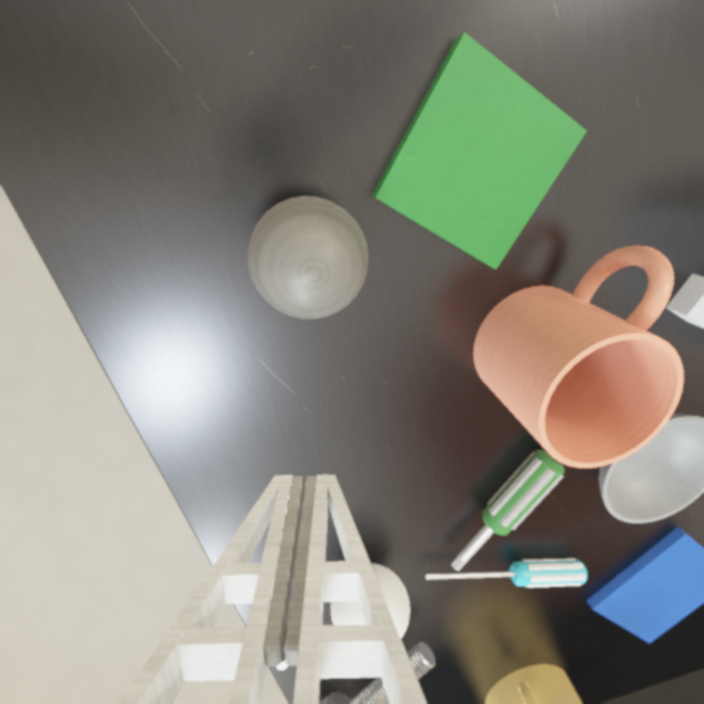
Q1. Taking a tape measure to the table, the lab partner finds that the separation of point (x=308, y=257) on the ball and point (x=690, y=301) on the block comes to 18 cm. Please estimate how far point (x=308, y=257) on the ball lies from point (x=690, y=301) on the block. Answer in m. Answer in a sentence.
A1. It comes to 0.18 m.

